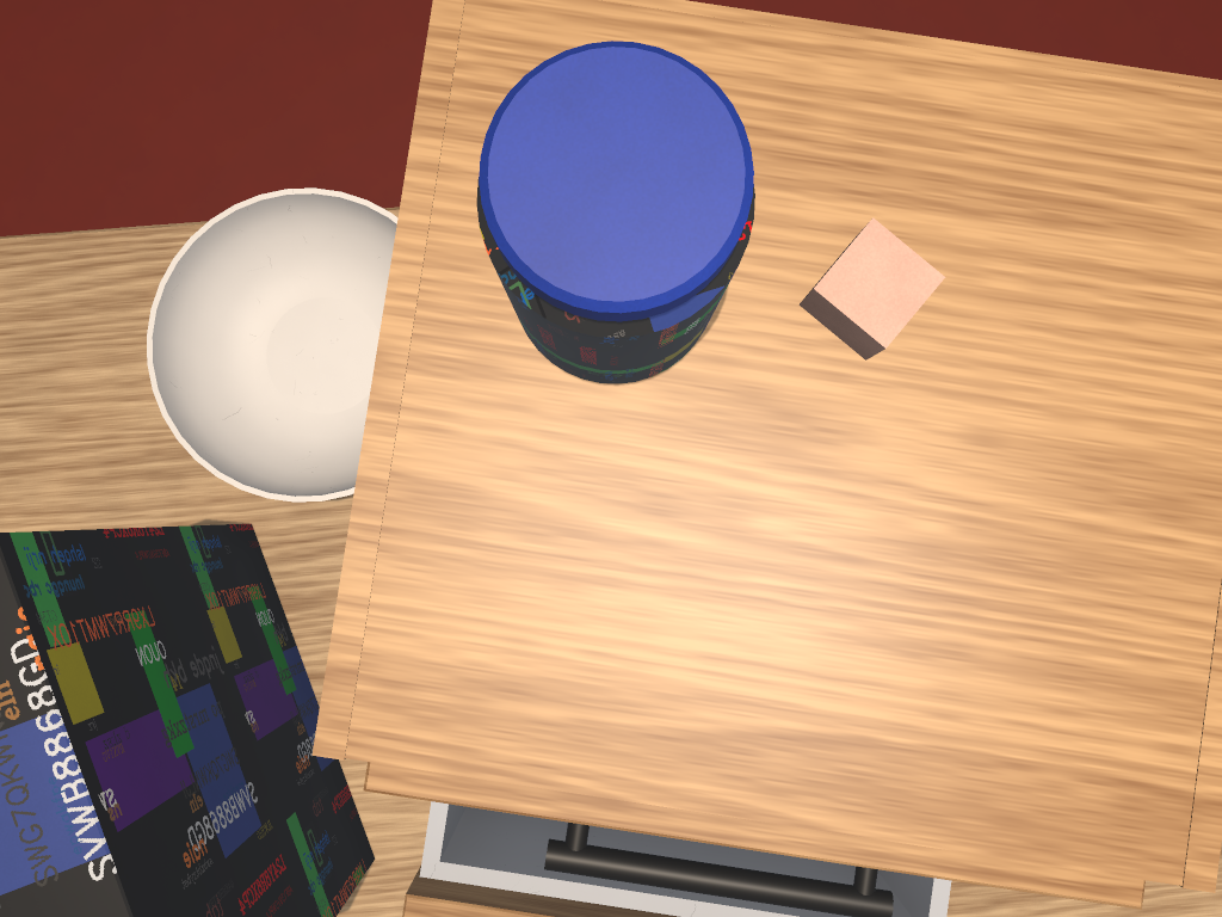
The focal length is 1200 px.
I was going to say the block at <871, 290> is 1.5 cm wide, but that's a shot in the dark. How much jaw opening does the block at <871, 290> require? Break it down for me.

Depth ≈ 33.7 cm
Endpoints: (835, 260), (908, 321)
Size in the image = √((908 − 835)² + (321 − 260)²) = 95 px
True size = depth × size in the image / focal length = 33.7 × 95 / 1200 = 2.7 cm
